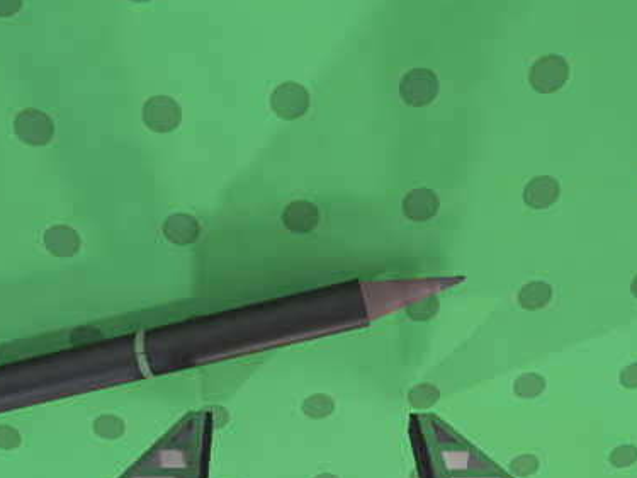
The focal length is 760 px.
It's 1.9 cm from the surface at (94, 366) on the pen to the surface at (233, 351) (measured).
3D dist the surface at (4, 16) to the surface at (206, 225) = 3.5 cm.
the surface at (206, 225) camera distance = 10 cm.
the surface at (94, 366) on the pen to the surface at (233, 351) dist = 1.9 cm.
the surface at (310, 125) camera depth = 9.4 cm.
